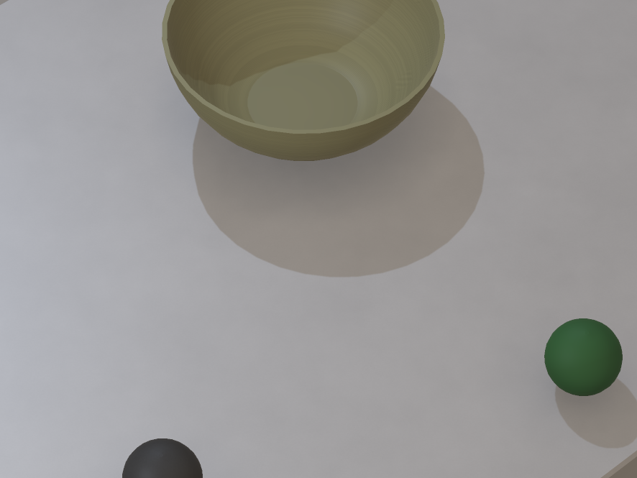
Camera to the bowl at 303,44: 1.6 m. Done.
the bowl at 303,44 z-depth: 1.6 m
